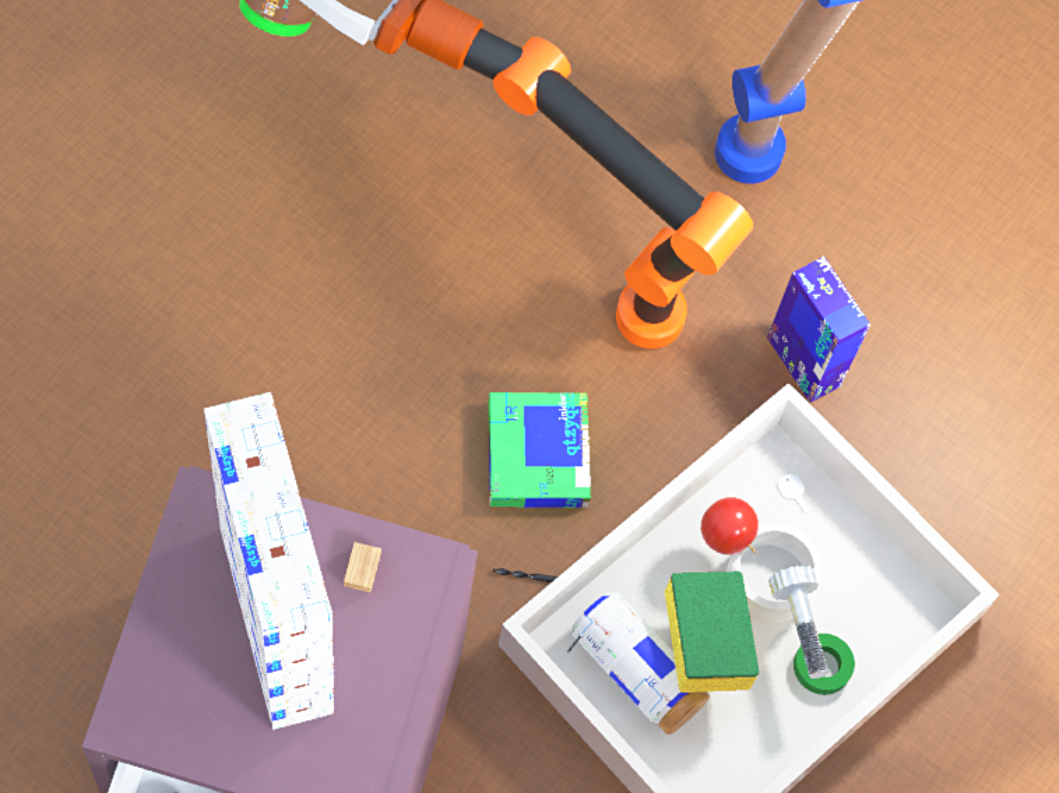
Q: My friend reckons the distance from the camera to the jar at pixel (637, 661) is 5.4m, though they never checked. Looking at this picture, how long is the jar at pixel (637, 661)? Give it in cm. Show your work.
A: Distance ≈ 250.5 cm
Opposite edges: (590, 608), (691, 718)
Size in the image = √((691 − 590)² + (718 − 608)²) = 149 px
Focal length ≈ 2520 px
True size = distance × size in the image / focal length = 250.5 × 149 / 2520 = 14.8 cm
